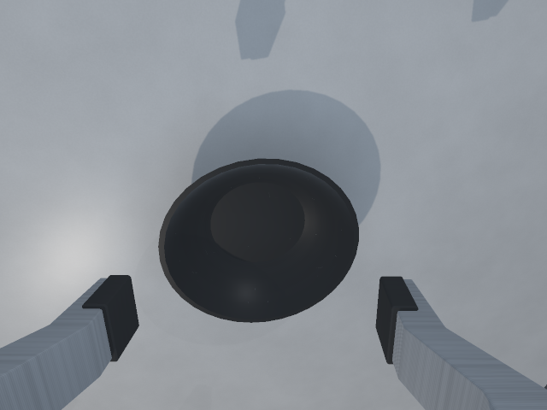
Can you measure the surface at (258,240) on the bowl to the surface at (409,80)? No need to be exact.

about 0.13 metres

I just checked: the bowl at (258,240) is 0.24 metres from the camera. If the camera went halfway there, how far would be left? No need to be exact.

0.12 metres

